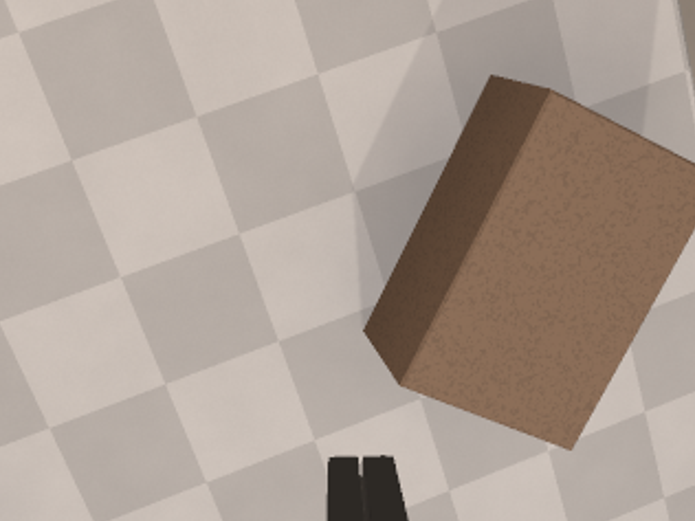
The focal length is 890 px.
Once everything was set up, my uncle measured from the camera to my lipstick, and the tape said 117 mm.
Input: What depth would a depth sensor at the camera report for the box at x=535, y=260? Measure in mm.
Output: Roughly 238 mm.
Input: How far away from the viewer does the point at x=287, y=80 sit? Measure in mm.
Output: Roughly 252 mm.
